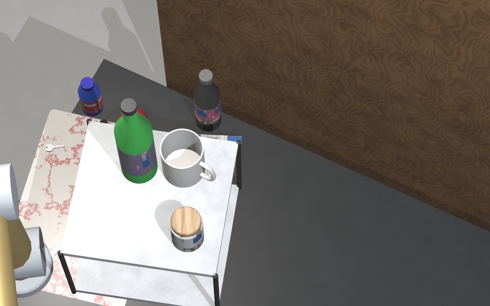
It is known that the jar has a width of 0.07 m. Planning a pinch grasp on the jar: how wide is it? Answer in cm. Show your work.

True size = 7.0 cm (your figure)
No estimate is needed, so the answer is 7.0 cm.
